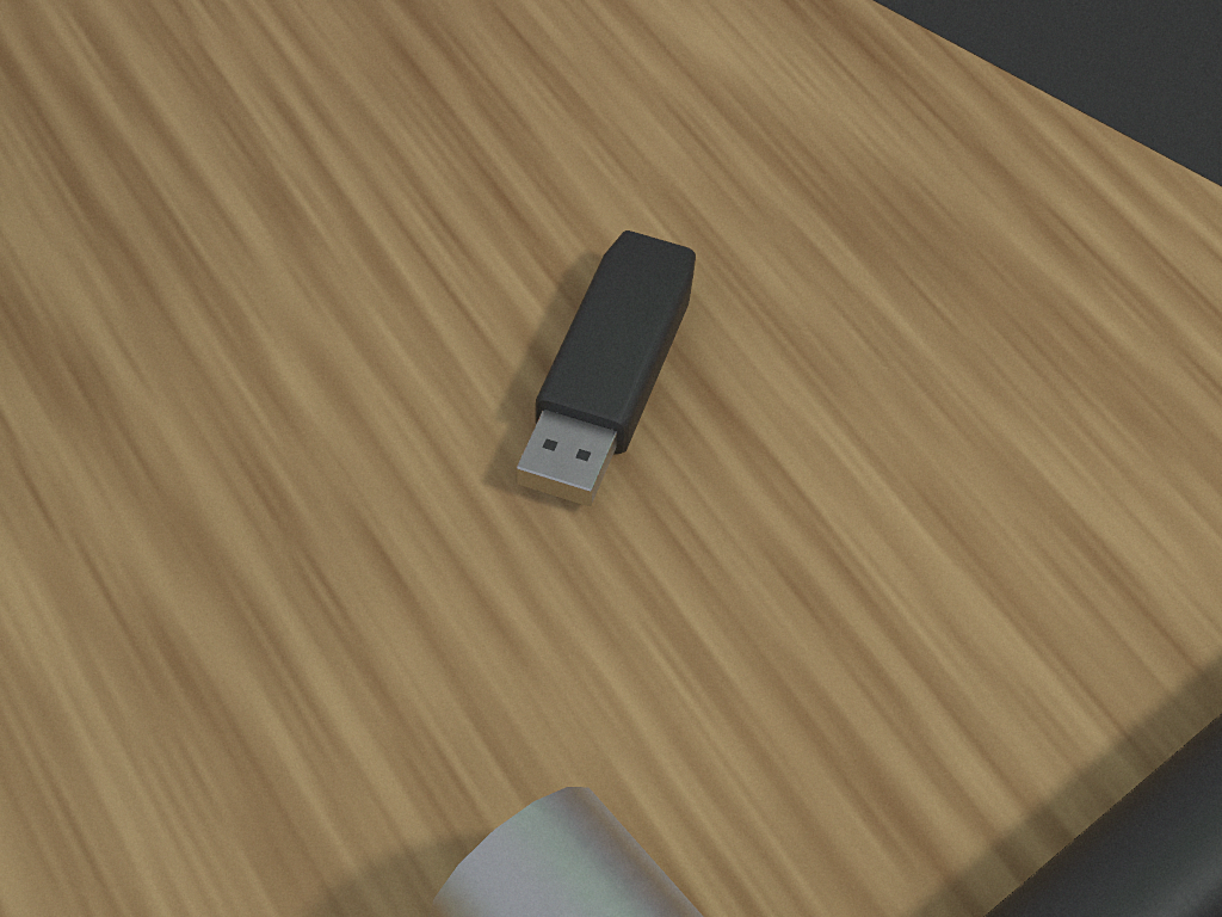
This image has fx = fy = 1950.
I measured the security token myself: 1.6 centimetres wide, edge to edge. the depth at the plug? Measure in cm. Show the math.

Real span ~ 1.6 cm
Edge pixels: (560, 347), (653, 387)
Apparent span = sqrt((653 - 560)**2 + (387 - 347)**2) = 101 px
Depth = focal length * real span / apparent span = 1950 * 1.6 / 101 = 30.9 cm
